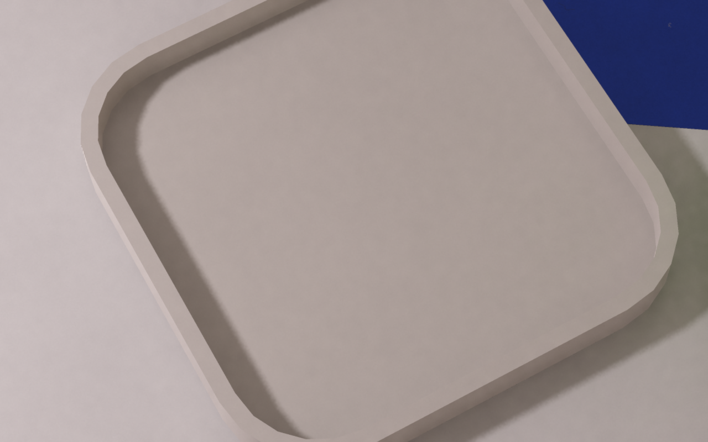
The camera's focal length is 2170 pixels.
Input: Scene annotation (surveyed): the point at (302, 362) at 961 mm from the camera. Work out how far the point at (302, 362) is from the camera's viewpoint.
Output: The answer is 961 mm.
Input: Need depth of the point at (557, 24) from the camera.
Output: 1013 mm.
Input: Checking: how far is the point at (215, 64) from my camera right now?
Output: It's 1025 mm away.
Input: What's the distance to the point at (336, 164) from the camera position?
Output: 1002 mm from the camera.
